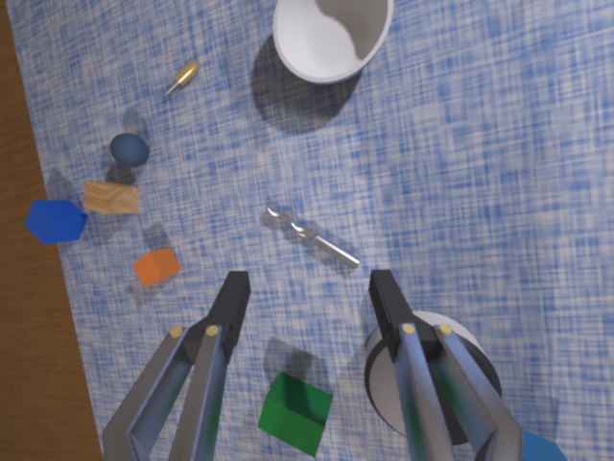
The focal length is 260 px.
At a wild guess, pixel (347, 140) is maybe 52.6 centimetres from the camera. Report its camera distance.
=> 20.5 centimetres.
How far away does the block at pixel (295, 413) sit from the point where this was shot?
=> 20.4 centimetres.
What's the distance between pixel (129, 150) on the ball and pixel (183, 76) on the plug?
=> 8.1 centimetres.
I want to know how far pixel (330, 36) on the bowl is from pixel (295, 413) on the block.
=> 28.9 centimetres.
